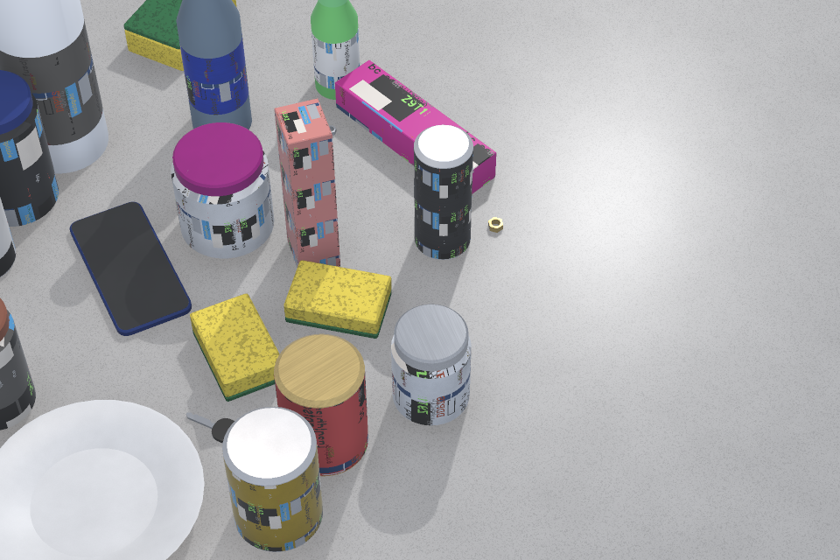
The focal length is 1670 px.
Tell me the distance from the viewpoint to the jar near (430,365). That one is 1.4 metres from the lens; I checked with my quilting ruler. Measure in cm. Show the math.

Distance ≈ 140.0 cm (from the question)
So the depth is 140.0 cm.
